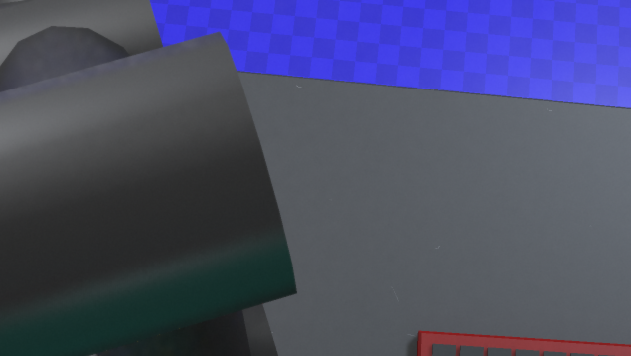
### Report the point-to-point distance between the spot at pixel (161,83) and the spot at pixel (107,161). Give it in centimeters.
Roughly 3 cm.

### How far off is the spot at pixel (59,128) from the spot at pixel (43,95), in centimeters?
Roughly 1.7 cm.

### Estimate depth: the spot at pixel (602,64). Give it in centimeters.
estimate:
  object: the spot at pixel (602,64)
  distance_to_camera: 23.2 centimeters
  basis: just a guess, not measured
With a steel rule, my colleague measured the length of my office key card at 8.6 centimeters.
Roughly 180.3 cm.

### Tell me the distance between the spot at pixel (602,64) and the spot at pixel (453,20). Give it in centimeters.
Roughly 21.2 cm.

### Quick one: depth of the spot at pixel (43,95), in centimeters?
Roughly 38.8 cm.

